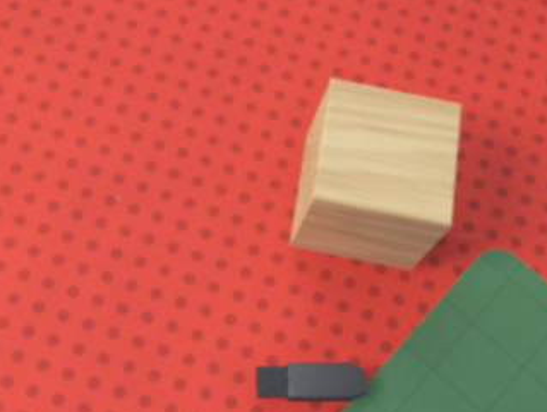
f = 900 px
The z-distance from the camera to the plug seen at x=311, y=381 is 0.35 metres.
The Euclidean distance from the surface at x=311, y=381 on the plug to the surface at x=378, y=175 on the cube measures 0.08 metres.
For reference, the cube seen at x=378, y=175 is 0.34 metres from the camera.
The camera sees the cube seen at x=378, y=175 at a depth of 0.34 metres.
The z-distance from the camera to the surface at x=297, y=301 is 0.37 metres.
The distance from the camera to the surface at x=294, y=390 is 0.35 metres.
